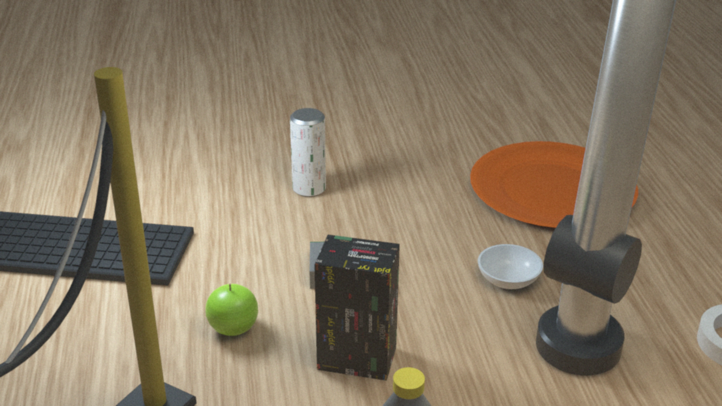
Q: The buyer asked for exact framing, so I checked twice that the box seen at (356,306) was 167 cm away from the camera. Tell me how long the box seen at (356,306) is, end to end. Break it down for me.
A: Distance from the camera = 167.0 cm (from the question)
Opposite edges: (353, 375), (357, 238)
Size in pixels = sqrt((357 - 353)^2 + (375 - 238)^2) = 137 px
Focal length ≈ 1000 px
Real size = distance from the camera * size in pixels / focal length = 167.0 * 137 / 1000 = 22.9 cm
